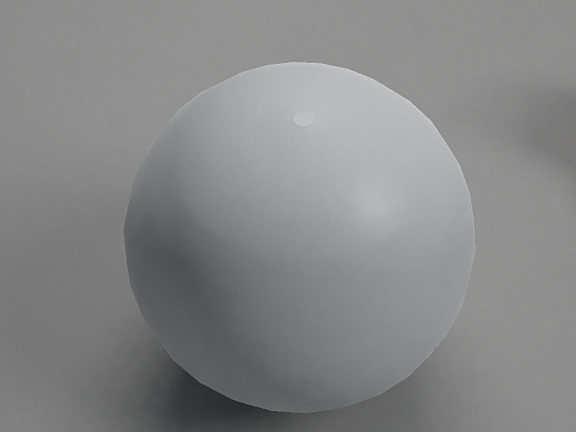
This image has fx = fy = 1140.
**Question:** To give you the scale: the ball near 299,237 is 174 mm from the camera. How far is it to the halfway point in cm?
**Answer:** 8.7 cm.

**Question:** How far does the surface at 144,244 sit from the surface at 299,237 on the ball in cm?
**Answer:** 2.9 cm.

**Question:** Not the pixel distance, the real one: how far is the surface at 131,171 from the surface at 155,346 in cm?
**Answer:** 4.7 cm.

